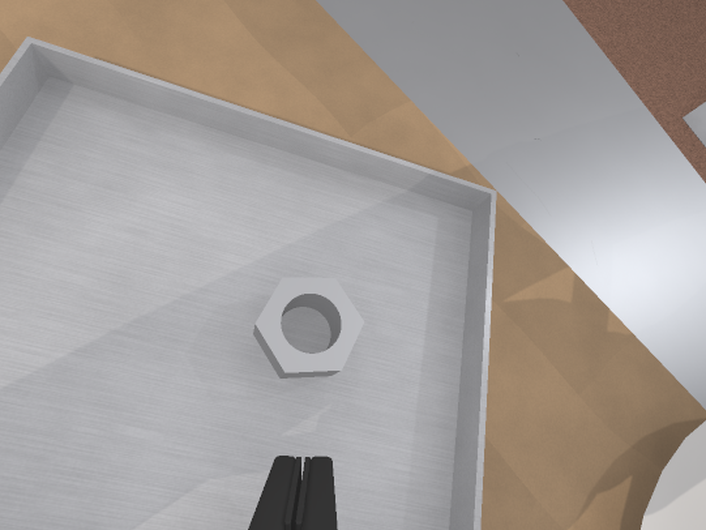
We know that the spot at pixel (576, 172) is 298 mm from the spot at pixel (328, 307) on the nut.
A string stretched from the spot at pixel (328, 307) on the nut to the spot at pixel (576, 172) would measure 298 mm.
